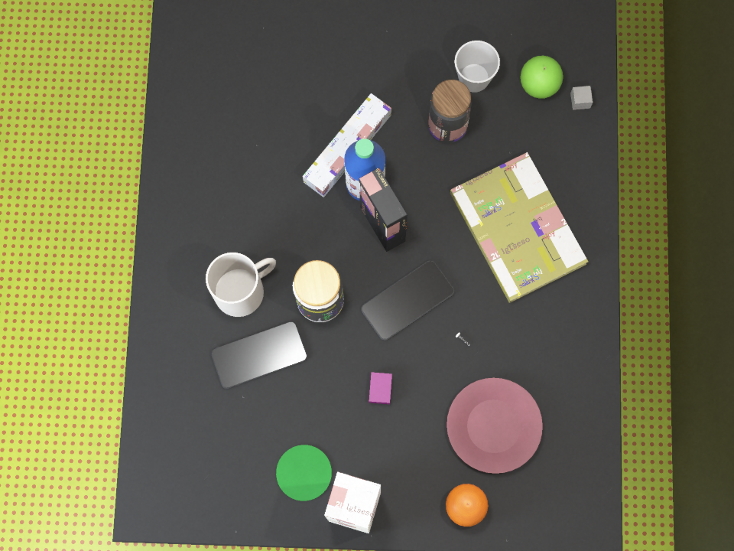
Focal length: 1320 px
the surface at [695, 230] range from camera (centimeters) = 288
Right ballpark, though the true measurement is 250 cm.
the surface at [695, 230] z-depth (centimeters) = 250
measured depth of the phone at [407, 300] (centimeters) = 200
